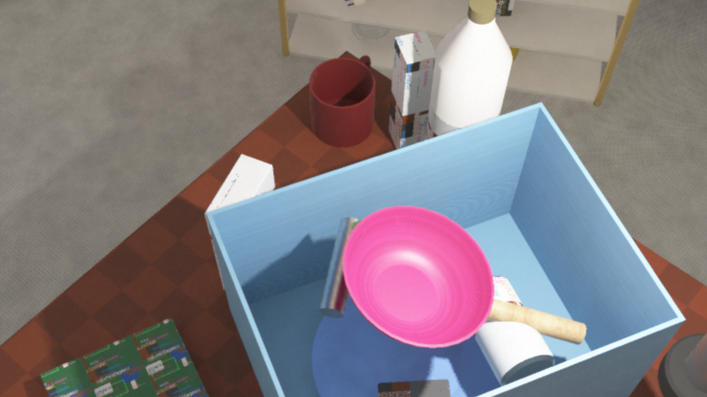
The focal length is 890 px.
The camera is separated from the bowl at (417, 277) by 38 inches.
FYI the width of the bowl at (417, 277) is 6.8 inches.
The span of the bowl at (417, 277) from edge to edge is 6.8 inches.
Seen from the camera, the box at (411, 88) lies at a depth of 46.6 inches.
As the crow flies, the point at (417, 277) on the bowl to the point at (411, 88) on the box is 12.1 inches.
